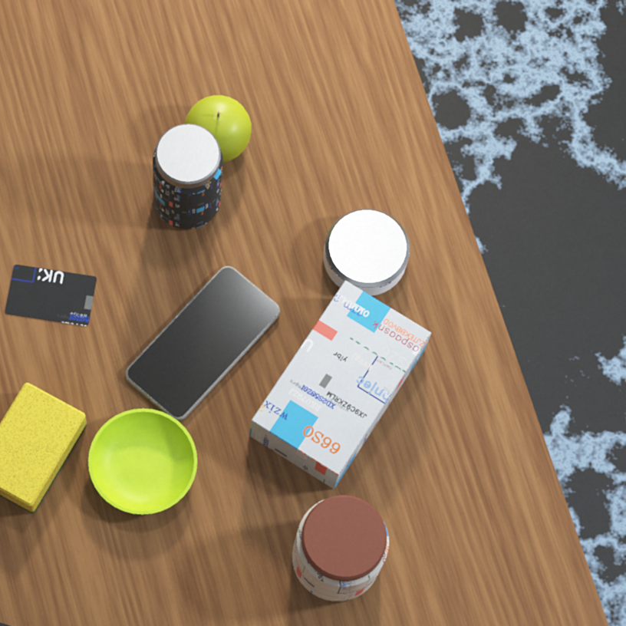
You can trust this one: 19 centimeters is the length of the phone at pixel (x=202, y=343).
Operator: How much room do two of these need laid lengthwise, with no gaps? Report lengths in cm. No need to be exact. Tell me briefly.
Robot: That comes to 38 centimeters.
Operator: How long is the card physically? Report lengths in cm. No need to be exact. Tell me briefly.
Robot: It's 10 centimeters long.
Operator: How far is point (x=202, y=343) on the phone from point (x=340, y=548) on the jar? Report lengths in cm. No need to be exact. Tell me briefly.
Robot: It comes to 33 centimeters.
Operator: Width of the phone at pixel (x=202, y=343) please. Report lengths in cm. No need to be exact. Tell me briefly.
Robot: 9 centimeters wide.
